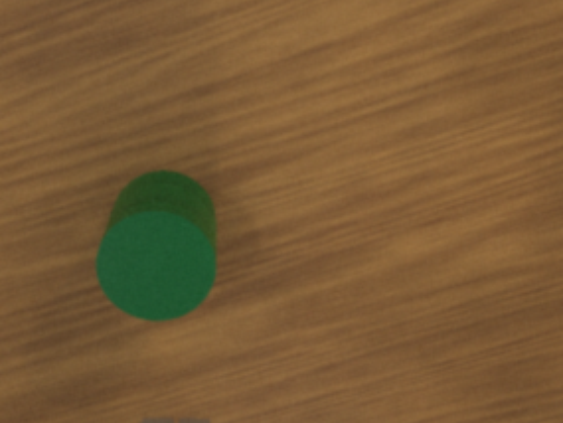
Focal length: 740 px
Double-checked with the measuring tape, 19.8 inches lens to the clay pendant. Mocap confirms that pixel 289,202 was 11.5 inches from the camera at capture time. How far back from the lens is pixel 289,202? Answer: Based on your figure, 11.5 inches.
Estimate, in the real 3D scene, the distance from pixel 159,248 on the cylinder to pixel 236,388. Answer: It comes to 3.9 inches.
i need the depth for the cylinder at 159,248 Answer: Depth: 9.7 inches.
